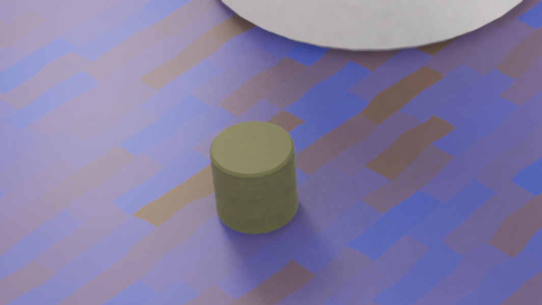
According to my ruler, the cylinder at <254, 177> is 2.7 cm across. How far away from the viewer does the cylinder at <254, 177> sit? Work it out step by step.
Physical size: about 2.7 cm (from the question)
Endpoints: (213, 180), (296, 174)
Size in pixels = sqrt((296 - 213)^2 + (180 - 174)^2) = 83 px
Focal length: about 1520 px
Depth = focal length * physical size / size in pixels = 1520 * 2.7 / 83 = 49.4 cm
